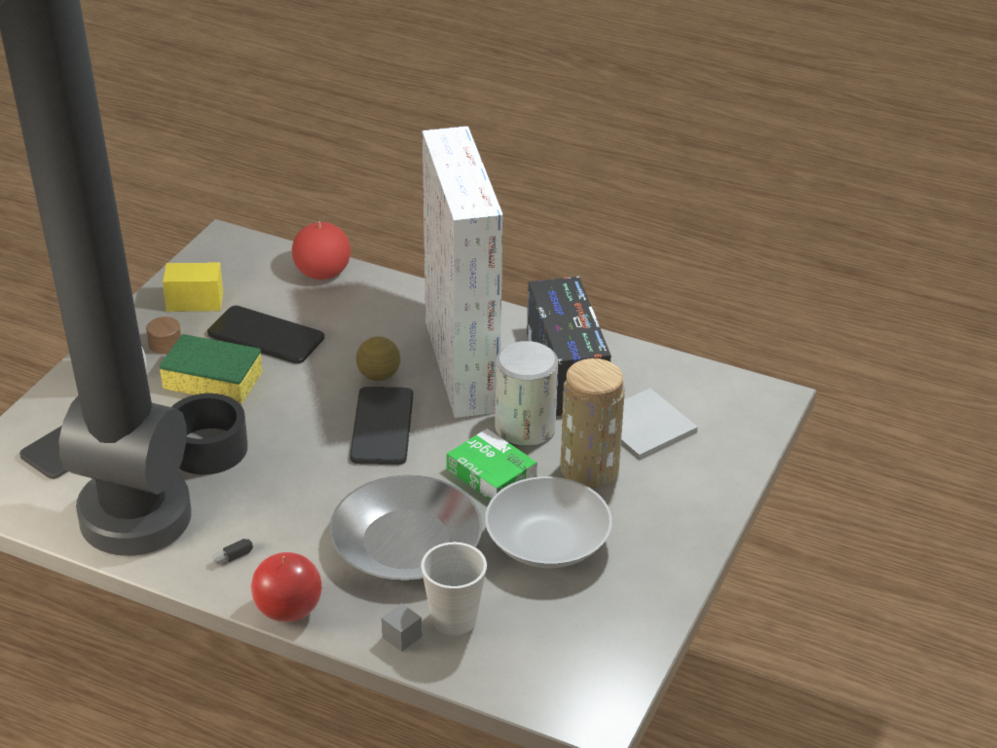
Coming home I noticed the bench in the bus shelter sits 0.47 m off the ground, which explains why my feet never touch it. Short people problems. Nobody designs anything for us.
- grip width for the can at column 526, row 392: 0.07 m
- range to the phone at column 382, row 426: 2.15 m
